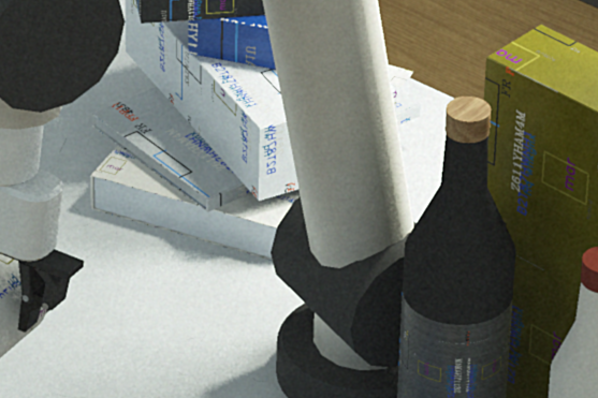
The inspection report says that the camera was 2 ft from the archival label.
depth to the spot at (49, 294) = 7 ft.
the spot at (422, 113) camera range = 9 ft.
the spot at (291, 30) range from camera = 7 ft.
